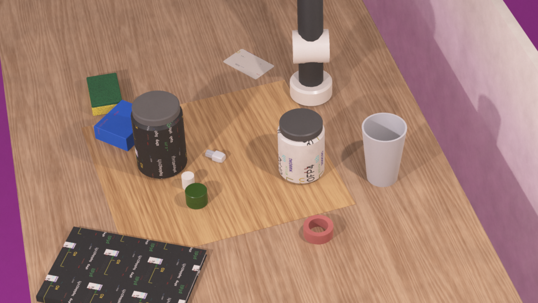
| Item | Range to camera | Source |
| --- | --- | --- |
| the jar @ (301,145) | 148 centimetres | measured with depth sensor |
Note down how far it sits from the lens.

148 centimetres

